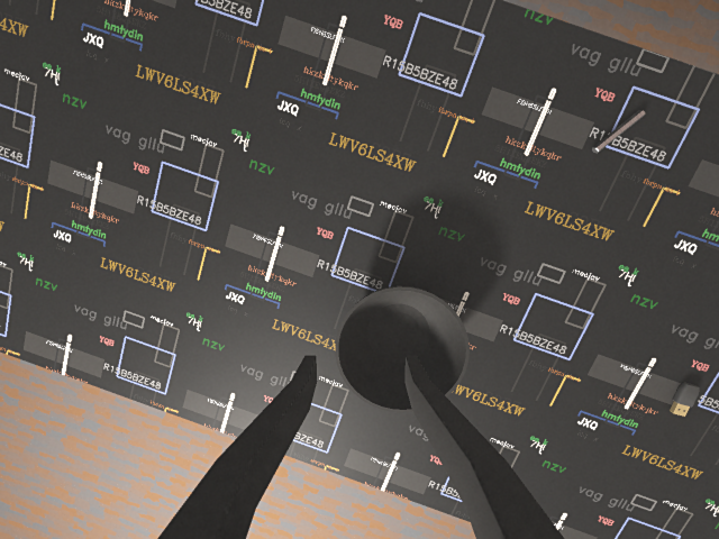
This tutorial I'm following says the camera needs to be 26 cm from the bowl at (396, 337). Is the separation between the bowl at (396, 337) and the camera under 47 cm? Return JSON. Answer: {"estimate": true}
